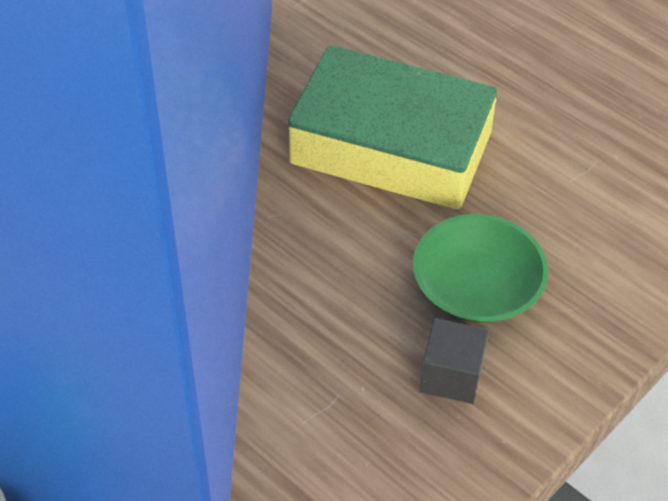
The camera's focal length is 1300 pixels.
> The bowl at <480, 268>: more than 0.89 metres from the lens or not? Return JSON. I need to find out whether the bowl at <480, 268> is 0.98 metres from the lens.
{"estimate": false}
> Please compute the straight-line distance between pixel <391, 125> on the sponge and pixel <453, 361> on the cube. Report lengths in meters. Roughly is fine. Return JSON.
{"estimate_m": 0.17}
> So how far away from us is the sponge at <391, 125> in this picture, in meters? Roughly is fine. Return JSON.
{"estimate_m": 0.79}
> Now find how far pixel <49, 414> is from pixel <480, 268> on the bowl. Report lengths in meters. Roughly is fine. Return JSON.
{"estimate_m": 0.33}
